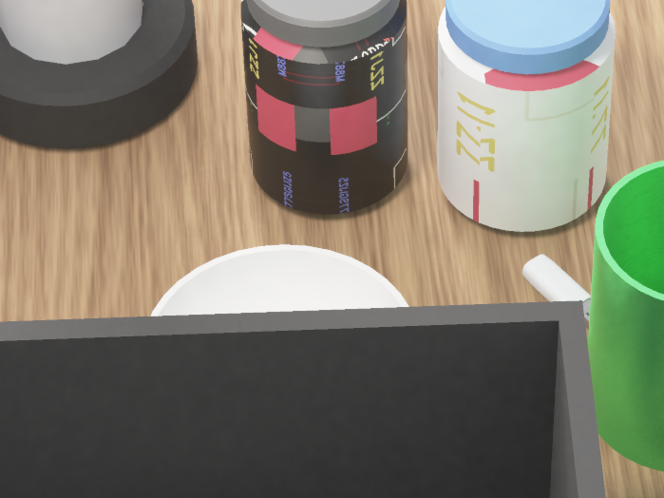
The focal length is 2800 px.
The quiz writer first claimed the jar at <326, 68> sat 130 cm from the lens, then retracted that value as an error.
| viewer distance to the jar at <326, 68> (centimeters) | 117.7 |
